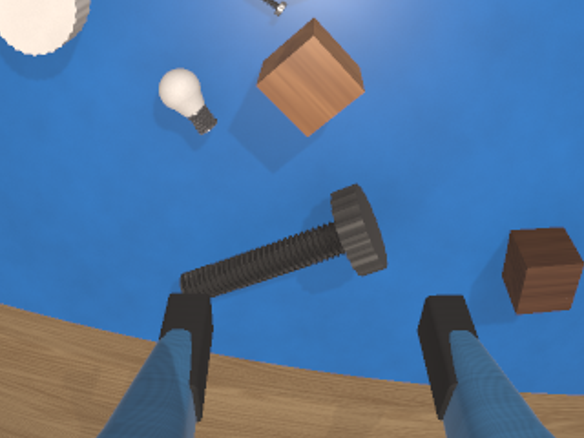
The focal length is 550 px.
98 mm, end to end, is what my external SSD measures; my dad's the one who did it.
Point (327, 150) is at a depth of 294 mm.
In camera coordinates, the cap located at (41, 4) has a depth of 233 mm.
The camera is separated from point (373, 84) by 271 mm.
